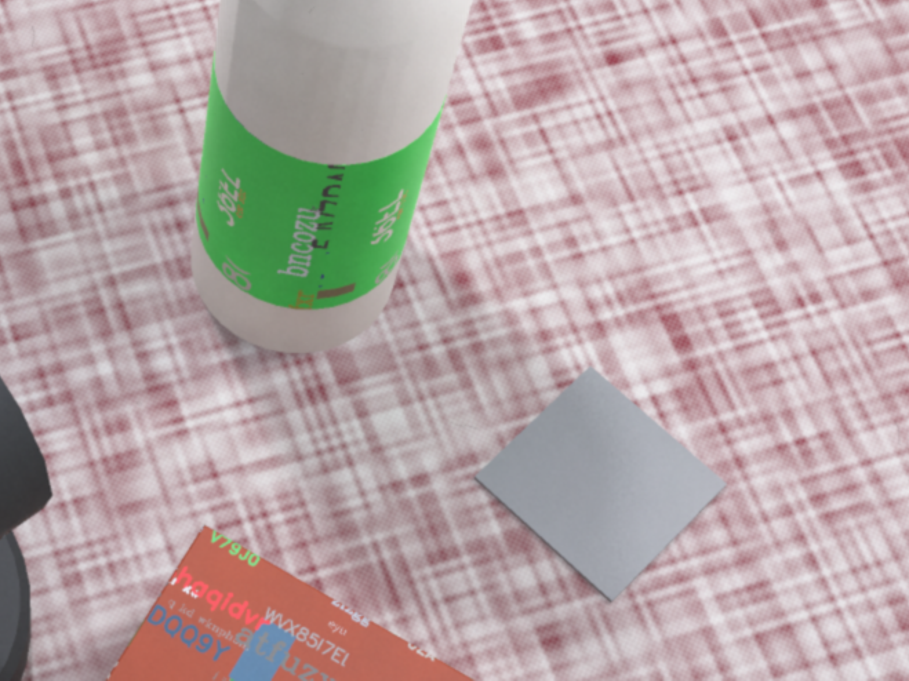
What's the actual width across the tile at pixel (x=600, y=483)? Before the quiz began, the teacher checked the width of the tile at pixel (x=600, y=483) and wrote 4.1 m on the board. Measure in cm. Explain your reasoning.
4.1 m can't be right, so I'll go by the picture.
Depth ≈ 97.0 cm
Edge pixels: (534, 421), (668, 542)
Size in pixels = sqrt((668 - 534)^2 + (542 - 421)^2) = 181 px
Focal length ≈ 2380 px
True size = depth * size in pixels / focal length = 97.0 * 181 / 2380 = 7.4 cm
